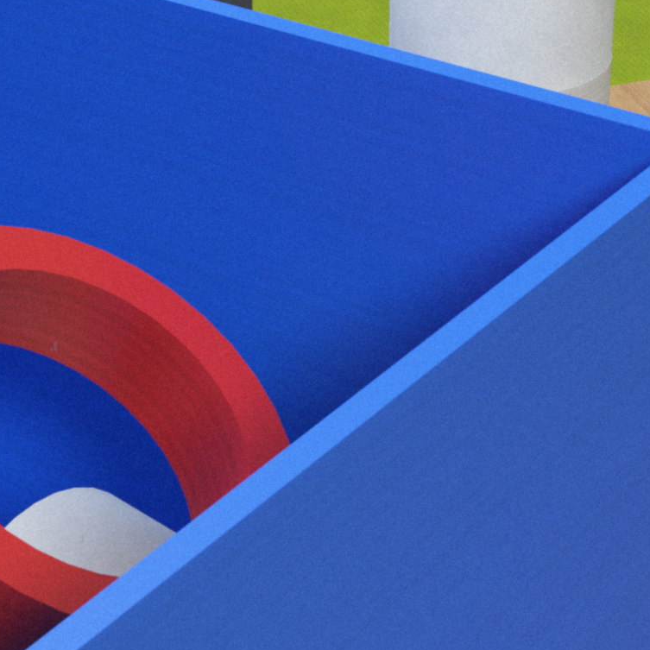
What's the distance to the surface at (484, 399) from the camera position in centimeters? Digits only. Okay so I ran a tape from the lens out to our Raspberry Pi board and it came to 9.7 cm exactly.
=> 42.6
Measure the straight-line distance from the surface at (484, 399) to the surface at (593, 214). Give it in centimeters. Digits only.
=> 4.9
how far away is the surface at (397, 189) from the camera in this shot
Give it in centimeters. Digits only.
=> 52.9
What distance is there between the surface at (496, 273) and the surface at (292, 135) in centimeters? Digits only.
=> 5.7
